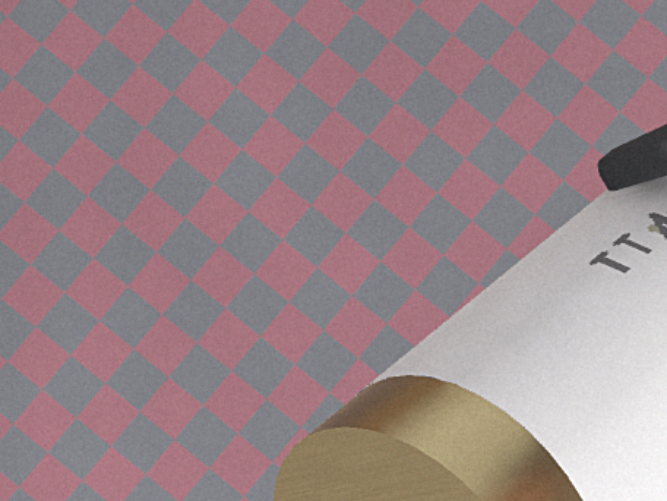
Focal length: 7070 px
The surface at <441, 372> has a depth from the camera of 40.8in.
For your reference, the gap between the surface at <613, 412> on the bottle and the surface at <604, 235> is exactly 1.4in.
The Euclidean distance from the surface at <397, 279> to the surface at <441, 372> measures 14.2in.
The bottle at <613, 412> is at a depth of 39.7in.
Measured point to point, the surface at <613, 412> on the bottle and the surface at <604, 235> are 1.4in apart.
